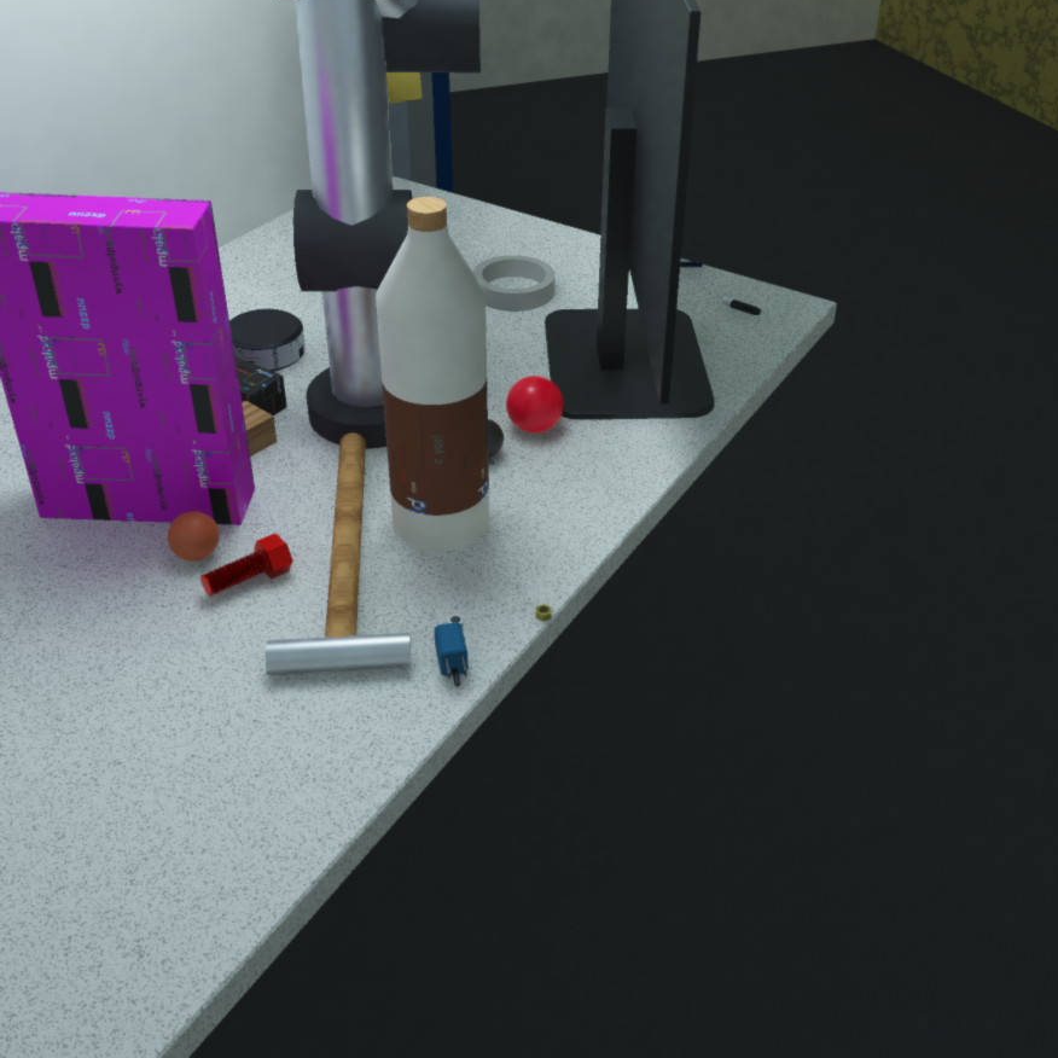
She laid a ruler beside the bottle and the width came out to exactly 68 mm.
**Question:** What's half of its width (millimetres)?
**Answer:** 34 mm

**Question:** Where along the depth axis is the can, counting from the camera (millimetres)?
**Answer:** 1074 mm

